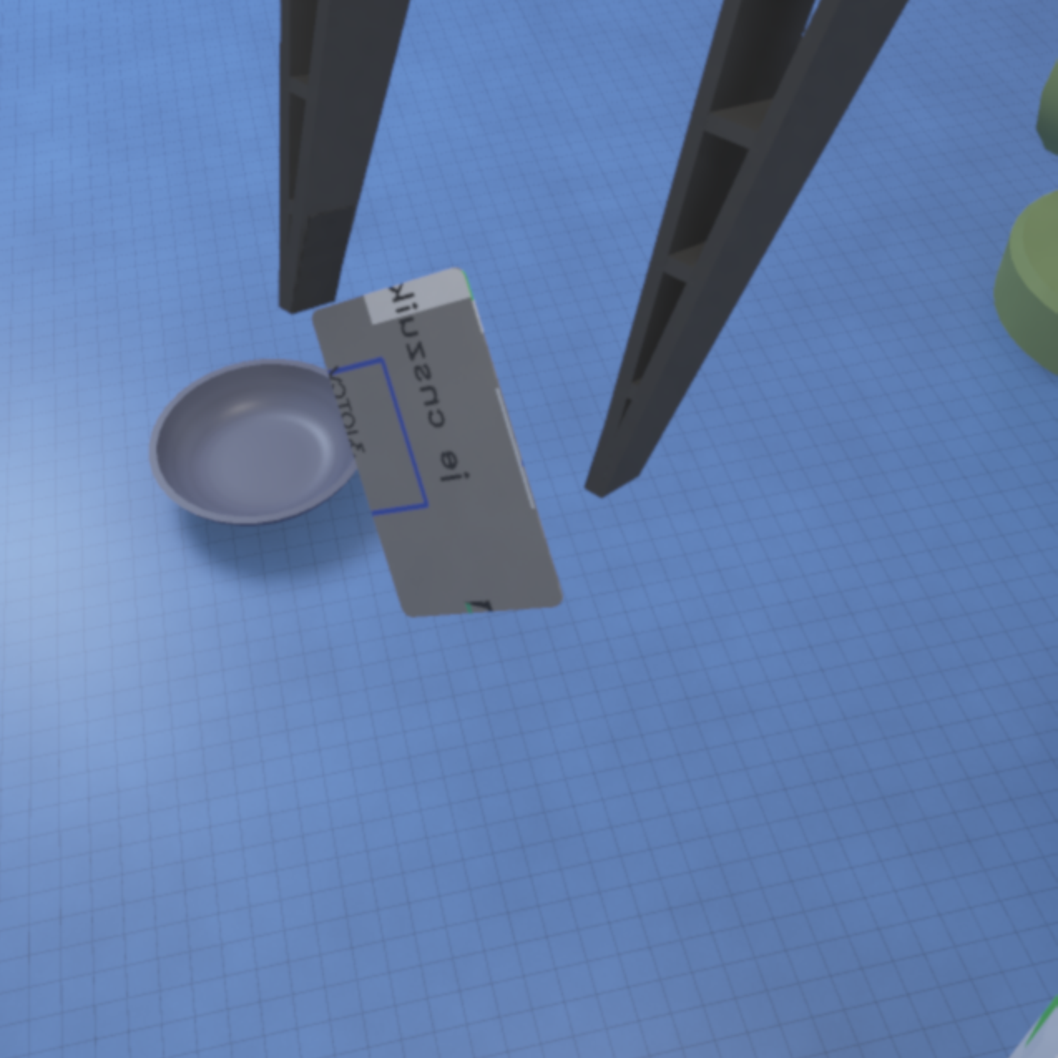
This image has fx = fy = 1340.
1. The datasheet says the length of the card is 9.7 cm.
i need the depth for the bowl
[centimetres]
It's 60 cm away.
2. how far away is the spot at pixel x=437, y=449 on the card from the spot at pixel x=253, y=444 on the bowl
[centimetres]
It comes to 23.2 cm.
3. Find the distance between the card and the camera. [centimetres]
The depth is 38.2 cm.
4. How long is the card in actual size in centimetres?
That's given as 9.7 cm.
